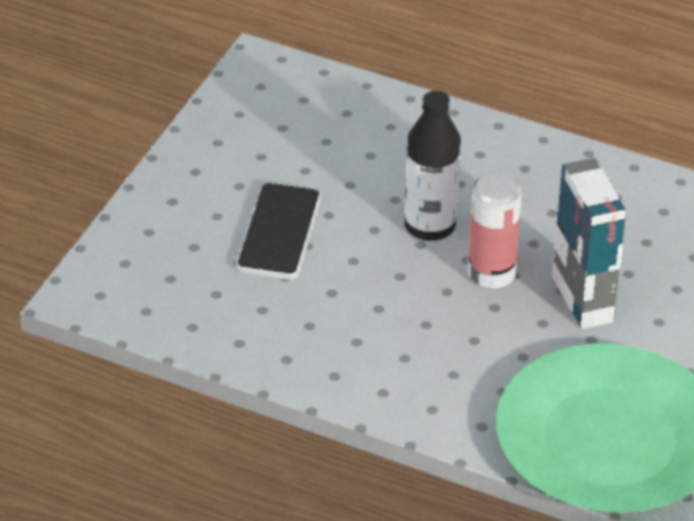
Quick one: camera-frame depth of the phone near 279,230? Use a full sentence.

Relative to the camera, the phone near 279,230 sits at a depth of 9.9 feet.

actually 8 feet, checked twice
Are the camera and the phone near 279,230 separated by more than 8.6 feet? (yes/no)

No

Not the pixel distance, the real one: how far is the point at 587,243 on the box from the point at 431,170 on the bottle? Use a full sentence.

The vector from the point at 587,243 on the box to the point at 431,170 on the bottle has a length of 0.6 feet.

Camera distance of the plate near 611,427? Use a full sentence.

The distance from the camera to the plate near 611,427 is 7.4 feet.

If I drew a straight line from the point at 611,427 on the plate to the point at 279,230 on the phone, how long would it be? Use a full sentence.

Going straight from the point at 611,427 on the plate to the point at 279,230 on the phone covers 1.2 feet.

